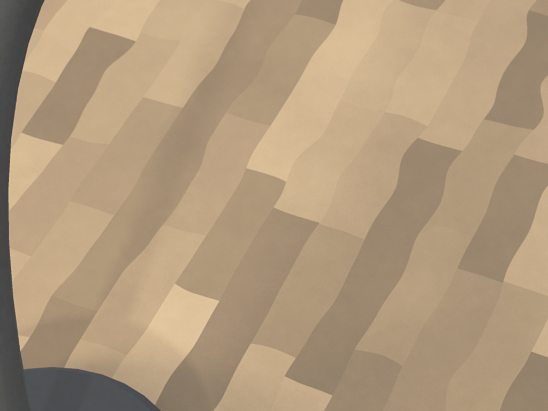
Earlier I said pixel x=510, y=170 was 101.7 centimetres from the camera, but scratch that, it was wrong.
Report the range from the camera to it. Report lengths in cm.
Estimated at 90.9 centimetres.
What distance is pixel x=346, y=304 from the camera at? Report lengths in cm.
It's 86.1 centimetres away.
